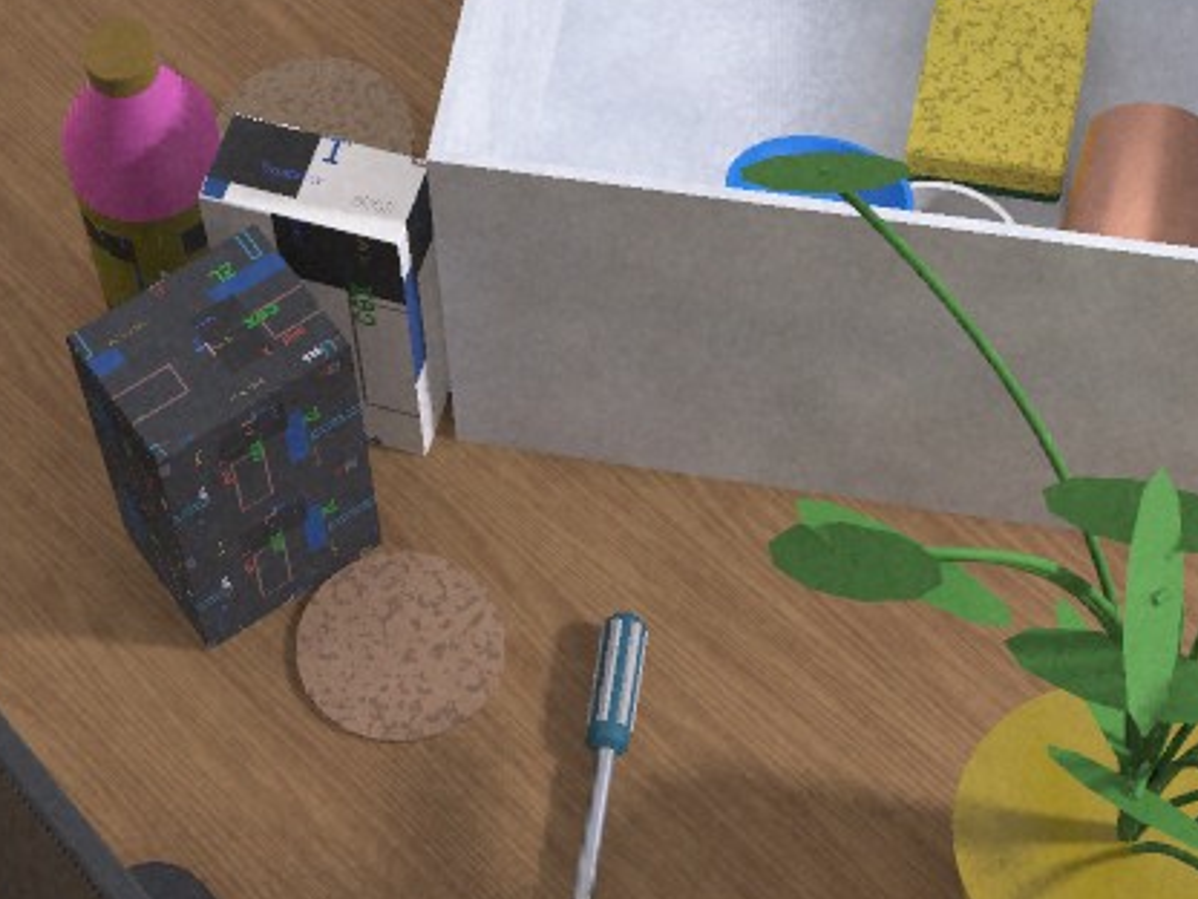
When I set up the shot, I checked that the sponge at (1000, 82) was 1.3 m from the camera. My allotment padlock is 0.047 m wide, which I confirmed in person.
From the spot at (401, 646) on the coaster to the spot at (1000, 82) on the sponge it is 0.3 m.
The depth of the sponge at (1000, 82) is 1.3 m.
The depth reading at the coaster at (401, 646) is 1.2 m.
